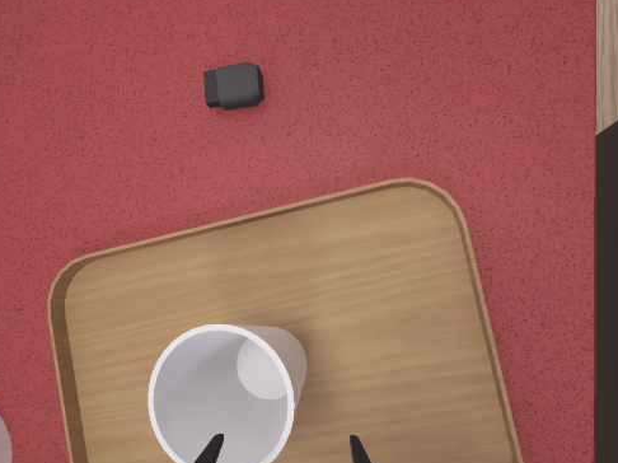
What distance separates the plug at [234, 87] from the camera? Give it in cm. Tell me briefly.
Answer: The plug at [234, 87] has a depth from the camera of 28.5 cm.
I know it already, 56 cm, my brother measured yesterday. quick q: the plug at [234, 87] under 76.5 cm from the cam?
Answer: Yes
